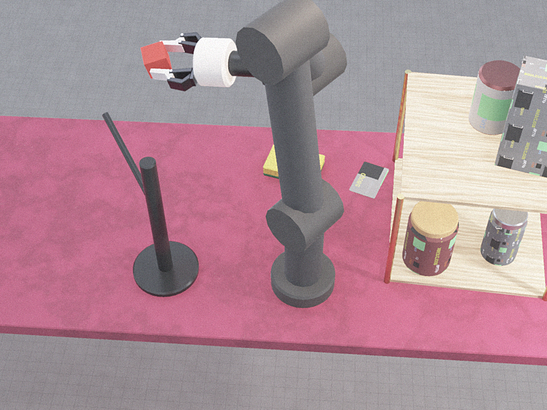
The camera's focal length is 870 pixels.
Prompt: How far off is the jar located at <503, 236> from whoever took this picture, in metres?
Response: Approximately 1.52 metres.

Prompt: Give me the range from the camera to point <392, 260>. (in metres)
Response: Approximately 1.52 metres.

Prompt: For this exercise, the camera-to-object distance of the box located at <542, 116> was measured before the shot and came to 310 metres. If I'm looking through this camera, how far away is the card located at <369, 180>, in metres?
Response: Approximately 1.74 metres.

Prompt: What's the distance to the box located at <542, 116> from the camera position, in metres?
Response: 310 metres can't be right. It looks like about 1.33 metres.

